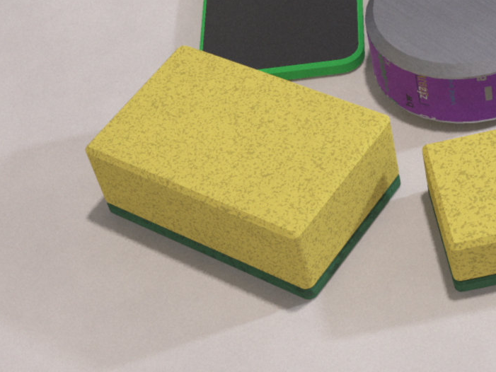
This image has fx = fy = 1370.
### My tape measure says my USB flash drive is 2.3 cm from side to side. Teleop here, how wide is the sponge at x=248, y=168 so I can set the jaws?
7.8 cm

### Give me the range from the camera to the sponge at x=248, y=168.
53.3 cm

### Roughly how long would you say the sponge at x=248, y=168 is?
11.3 cm

